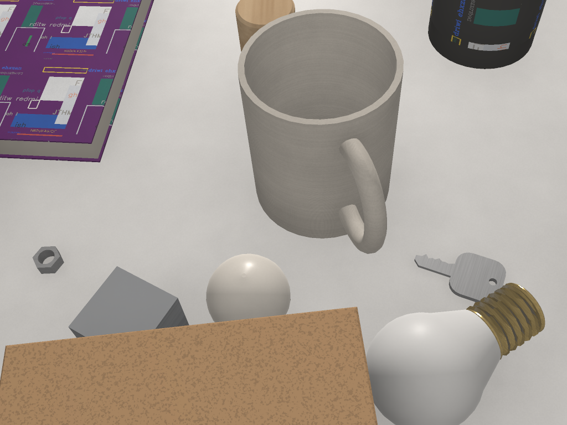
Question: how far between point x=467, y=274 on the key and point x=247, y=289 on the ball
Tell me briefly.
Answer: Around 11.5 cm, point to point.

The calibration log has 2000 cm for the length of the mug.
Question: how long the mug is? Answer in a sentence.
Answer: It looks closer to 11.5 cm, so I'd double-check that 2000 cm.

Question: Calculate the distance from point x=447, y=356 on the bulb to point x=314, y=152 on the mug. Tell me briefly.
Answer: Roughly 10.3 cm in a straight line.

